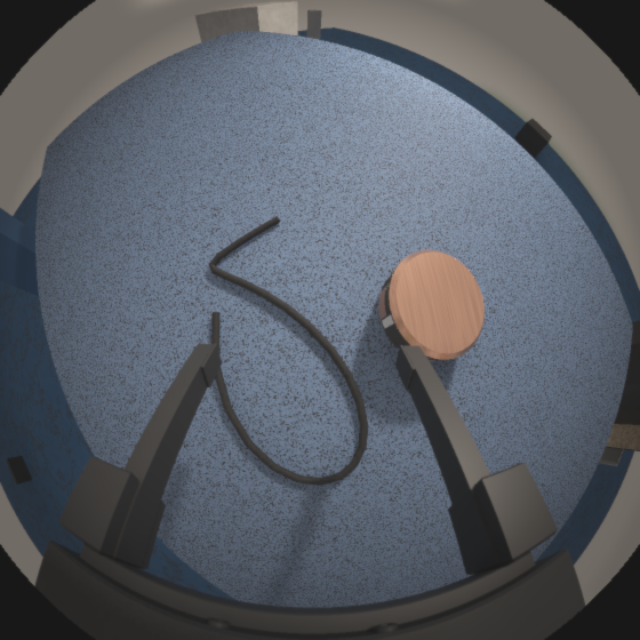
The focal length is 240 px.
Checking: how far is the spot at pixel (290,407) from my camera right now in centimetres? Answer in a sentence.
Its depth is about 17.4 cm.

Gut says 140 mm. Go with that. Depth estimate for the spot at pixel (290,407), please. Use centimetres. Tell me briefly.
Looks like 17.4 cm.

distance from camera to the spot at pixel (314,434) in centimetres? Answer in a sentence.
It's about 17 cm away.

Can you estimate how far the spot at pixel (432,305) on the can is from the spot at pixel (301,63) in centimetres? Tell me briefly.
~54.2 cm

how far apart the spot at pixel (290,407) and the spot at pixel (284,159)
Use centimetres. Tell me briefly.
Estimated: 24.6 cm.

